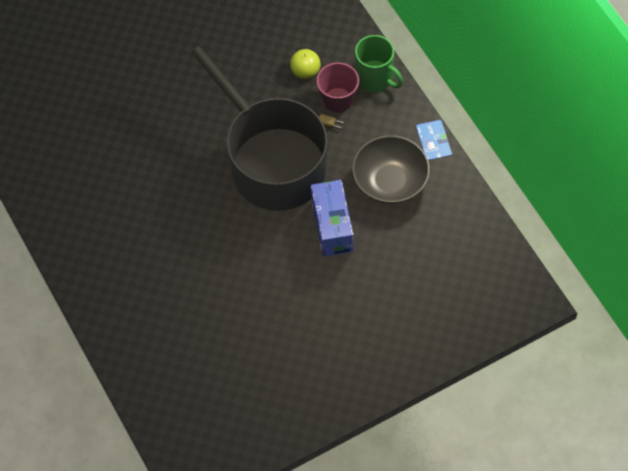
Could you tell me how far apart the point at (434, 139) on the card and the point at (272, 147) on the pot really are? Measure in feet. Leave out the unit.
1
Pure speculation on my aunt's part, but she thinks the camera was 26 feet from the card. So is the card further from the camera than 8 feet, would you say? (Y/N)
Y
